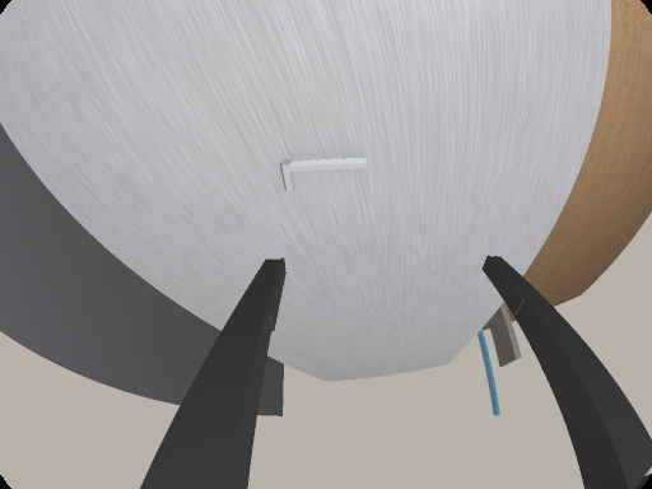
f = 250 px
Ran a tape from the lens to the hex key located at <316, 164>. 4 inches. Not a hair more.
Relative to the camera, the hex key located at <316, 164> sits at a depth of 4 inches.
